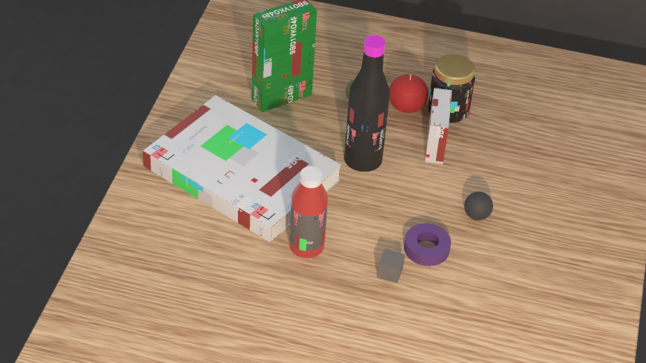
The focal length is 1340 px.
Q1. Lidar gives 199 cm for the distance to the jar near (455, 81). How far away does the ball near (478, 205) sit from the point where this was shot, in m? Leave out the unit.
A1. 1.88

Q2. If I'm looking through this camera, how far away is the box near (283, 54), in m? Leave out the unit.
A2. 1.99

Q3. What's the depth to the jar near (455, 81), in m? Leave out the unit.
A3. 1.99

